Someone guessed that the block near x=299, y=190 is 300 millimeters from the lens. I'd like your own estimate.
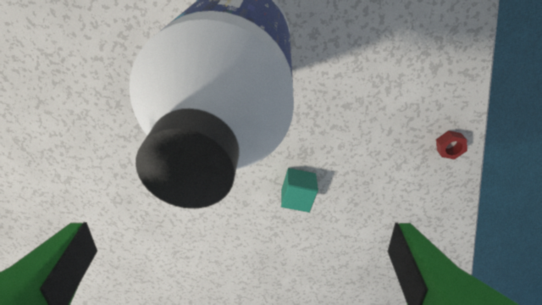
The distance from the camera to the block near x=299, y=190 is 271 millimeters.
